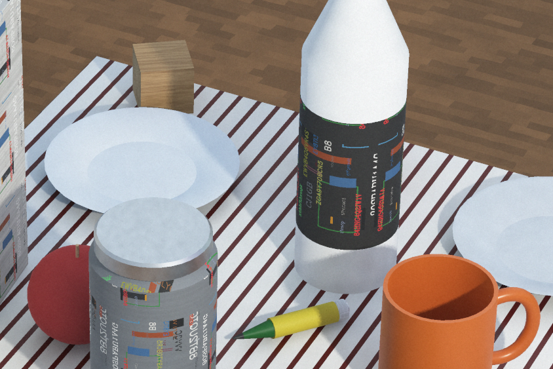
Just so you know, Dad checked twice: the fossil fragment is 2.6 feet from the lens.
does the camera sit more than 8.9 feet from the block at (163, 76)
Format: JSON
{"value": false}

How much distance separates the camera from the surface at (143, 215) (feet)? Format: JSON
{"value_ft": 6.5}

